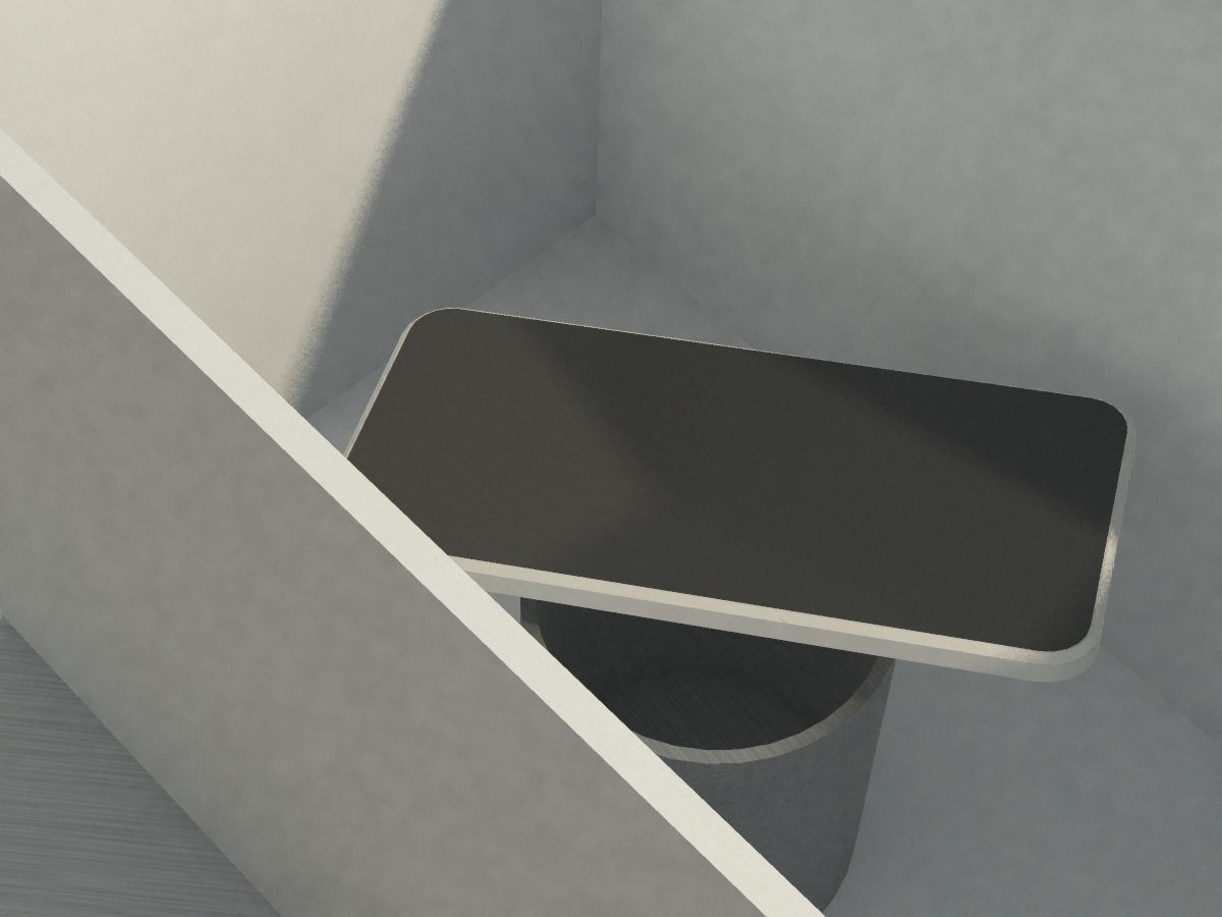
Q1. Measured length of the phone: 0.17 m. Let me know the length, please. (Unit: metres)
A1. 0.17 m

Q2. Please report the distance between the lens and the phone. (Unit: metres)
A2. 0.59 m

